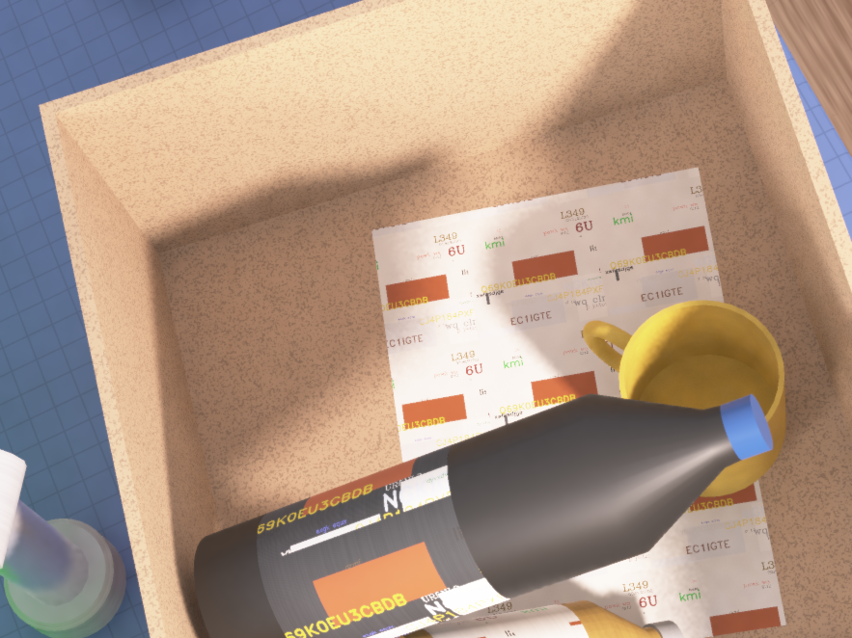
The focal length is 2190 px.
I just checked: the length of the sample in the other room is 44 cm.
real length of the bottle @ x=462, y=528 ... 32 cm
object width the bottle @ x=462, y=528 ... 9 cm
